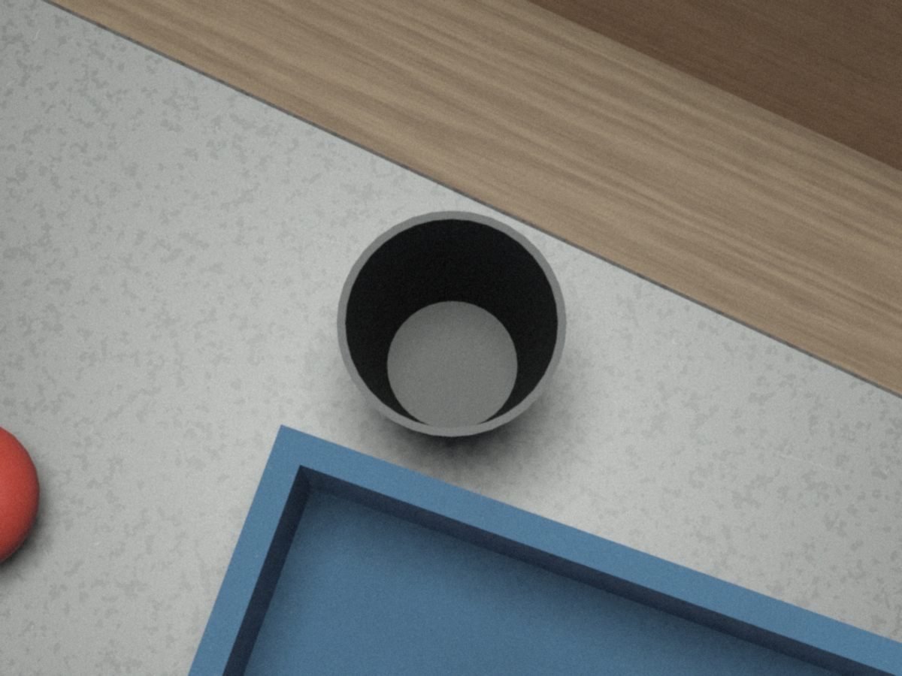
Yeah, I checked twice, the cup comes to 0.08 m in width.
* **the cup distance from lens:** 0.91 m.
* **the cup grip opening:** 0.08 m.
